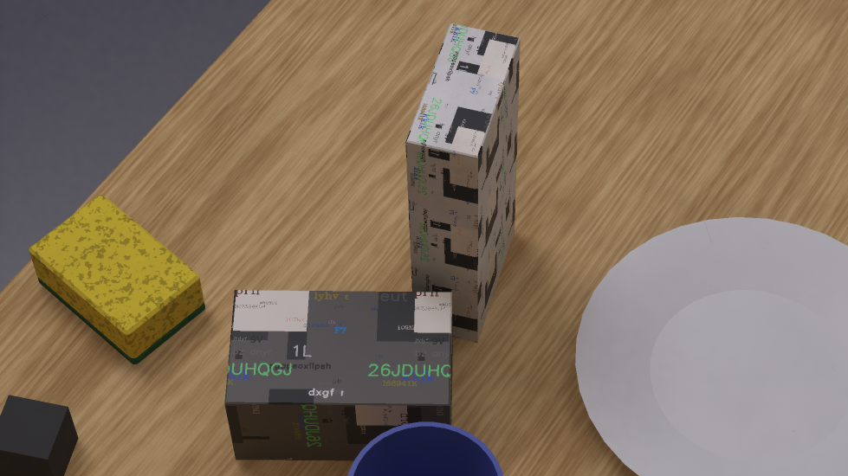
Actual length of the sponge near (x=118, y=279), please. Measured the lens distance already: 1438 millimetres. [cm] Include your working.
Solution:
Distance from the camera ≈ 143.8 cm (given)
Endpoints: (58, 225), (178, 330)
Size in the image = √((178 - 58)² + (330 - 225)²) = 159 px
Focal length ≈ 2040 px
Physical size = distance from the camera · size in the image / focal length = 143.8 · 159 / 2040 = 11.2 cm
